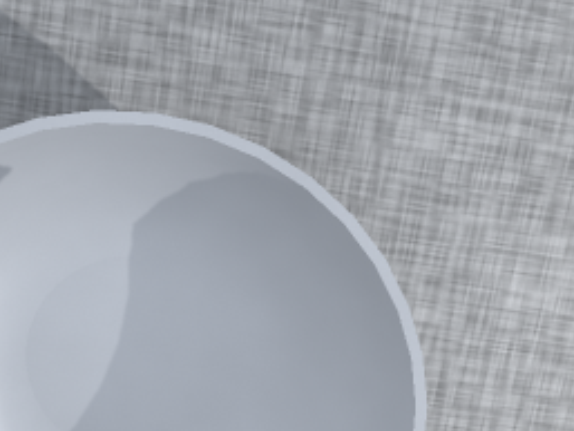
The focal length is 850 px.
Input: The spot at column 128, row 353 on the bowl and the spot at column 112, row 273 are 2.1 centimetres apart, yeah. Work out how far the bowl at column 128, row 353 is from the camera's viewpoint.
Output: about 20.9 centimetres
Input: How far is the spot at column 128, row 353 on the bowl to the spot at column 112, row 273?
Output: 2.1 centimetres
